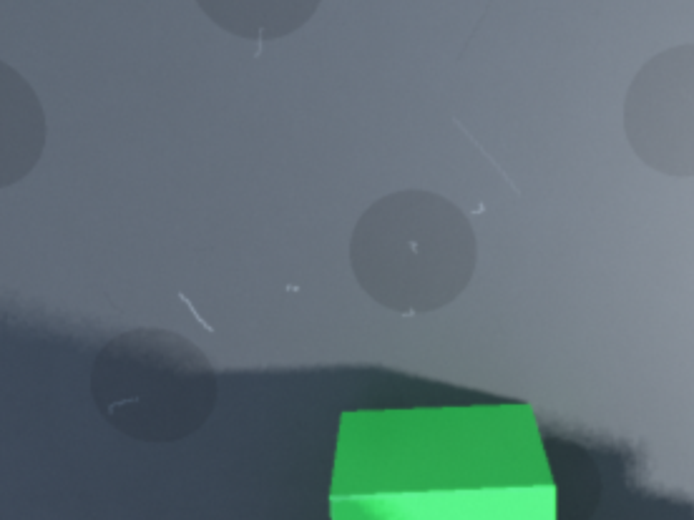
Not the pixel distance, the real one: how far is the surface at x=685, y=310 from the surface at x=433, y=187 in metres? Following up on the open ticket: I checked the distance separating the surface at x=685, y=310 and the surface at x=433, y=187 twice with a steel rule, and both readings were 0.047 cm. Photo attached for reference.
I think there's been a mix-up: it looks like 0.047 m, not 0.047 cm.
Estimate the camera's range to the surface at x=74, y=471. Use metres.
0.184 m
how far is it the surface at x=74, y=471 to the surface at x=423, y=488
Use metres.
0.067 m
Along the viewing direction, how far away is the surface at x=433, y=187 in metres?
0.169 m
